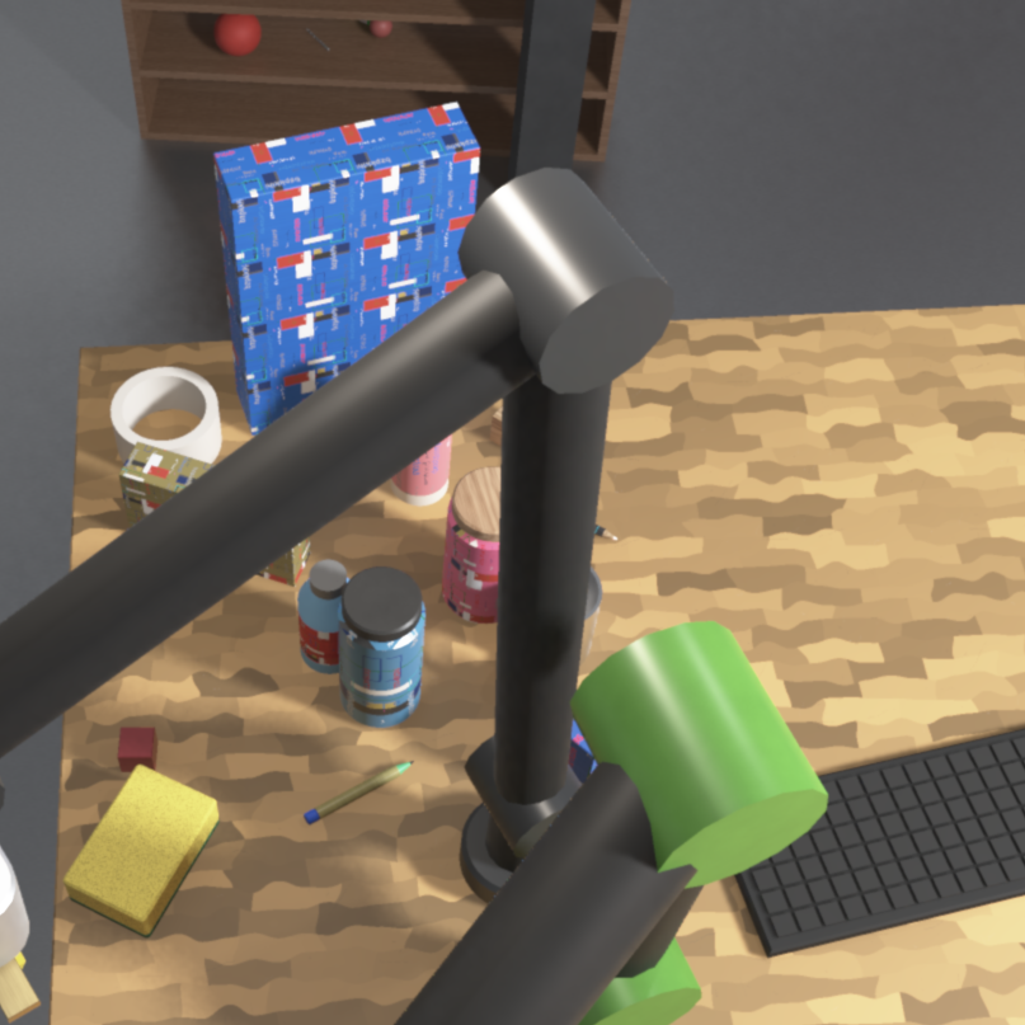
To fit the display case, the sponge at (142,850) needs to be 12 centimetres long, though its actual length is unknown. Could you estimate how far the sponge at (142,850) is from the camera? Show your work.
True size ≈ 11.7 cm
Opposite edges: (102, 915), (181, 783)
Size in the image = √((181 − 102)² + (915 − 783)²) = 154 px
Focal length ≈ 1620 px
Depth = focal length × true size ÷ size in the image = 1620 × 11.7 ÷ 154 = 123.1 cm
